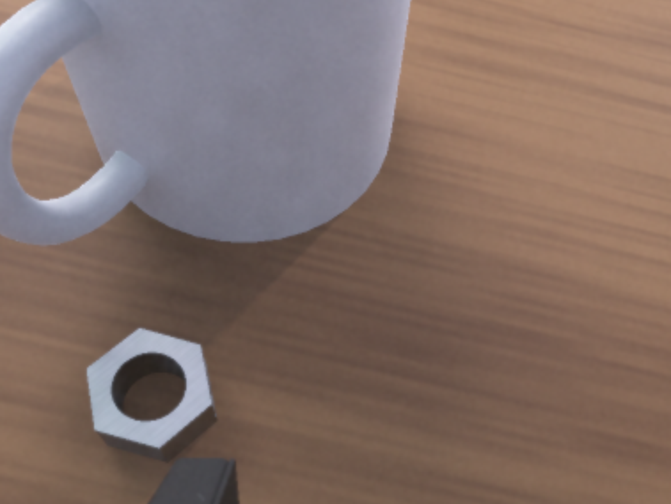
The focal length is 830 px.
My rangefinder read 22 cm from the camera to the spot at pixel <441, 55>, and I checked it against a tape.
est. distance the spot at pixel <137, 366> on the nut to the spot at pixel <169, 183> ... 3.8 cm.
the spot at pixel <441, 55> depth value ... 22 cm.
